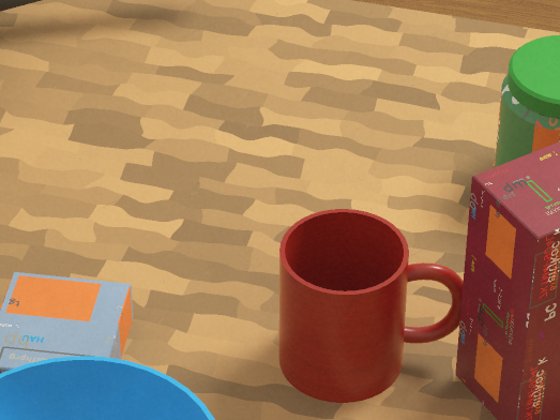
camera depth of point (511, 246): 1.14 m
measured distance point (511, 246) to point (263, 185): 0.28 m
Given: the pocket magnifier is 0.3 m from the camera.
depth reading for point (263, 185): 1.38 m
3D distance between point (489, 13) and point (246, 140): 1.53 m
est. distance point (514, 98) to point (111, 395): 0.34 m
